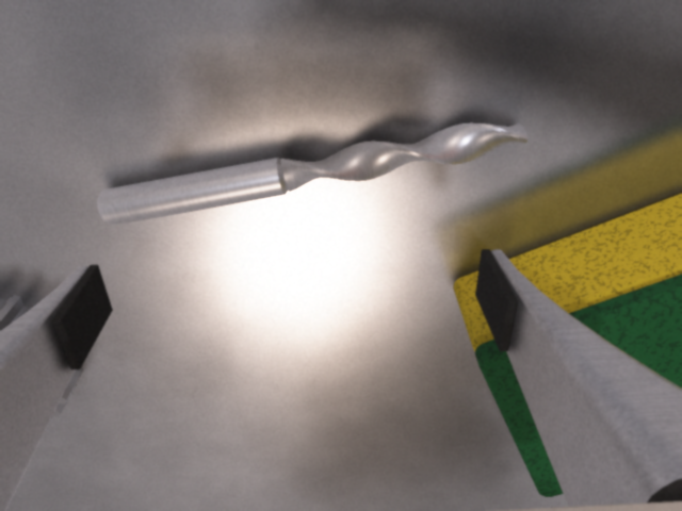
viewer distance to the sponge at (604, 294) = 13.6 cm
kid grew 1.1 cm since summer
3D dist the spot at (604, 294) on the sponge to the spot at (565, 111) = 5 cm
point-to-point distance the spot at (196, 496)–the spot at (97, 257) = 13 cm
